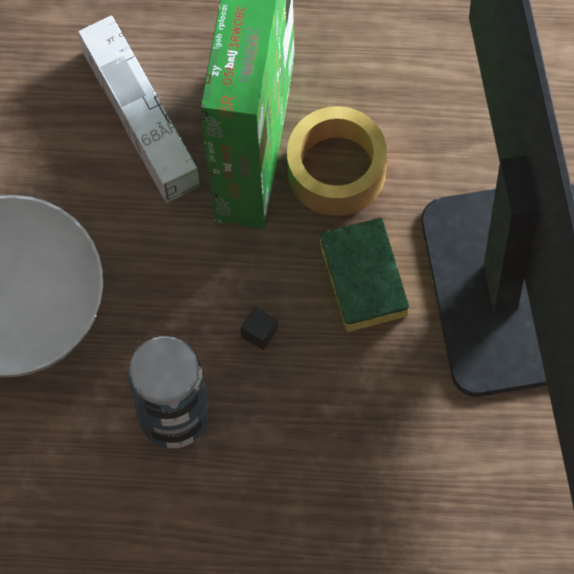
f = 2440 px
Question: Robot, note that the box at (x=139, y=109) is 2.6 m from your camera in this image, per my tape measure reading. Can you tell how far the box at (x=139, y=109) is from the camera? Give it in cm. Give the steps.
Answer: Distance from the camera = 260.0 cm (from the question)
No estimate is needed, so the answer is 260.0 cm.
